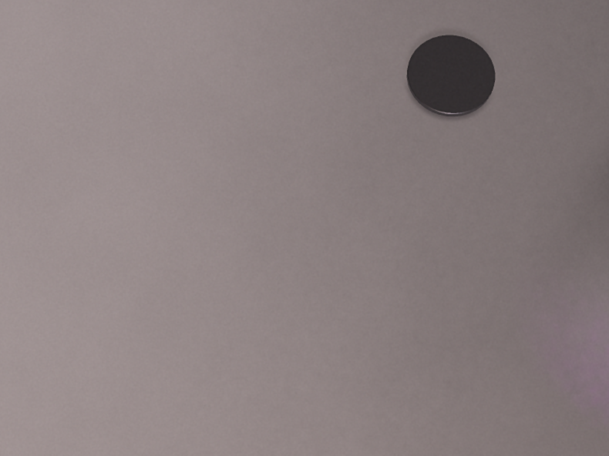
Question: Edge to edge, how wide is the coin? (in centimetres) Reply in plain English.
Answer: The physical width of the coin comes out to 2.5cm.

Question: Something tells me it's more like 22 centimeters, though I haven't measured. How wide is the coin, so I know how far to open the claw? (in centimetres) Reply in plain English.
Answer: Width-wise, the coin comes in at 2.5cm.

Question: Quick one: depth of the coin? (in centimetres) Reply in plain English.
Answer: The coin sits 64.2cm from the camera.

